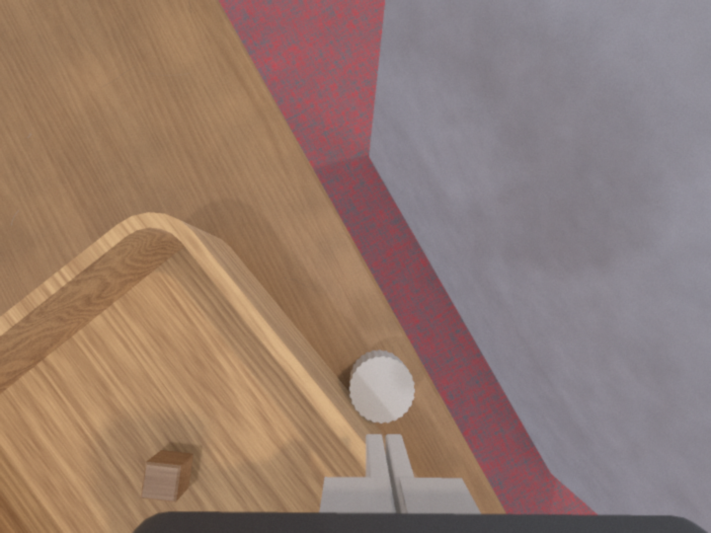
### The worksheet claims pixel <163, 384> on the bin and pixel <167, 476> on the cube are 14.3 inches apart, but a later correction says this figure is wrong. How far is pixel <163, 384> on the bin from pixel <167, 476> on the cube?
Close to 1.8 inches.

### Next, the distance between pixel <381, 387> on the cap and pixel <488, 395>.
roughly 36.5 inches

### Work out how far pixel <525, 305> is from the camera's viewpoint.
Somewhere near 23.8 inches.

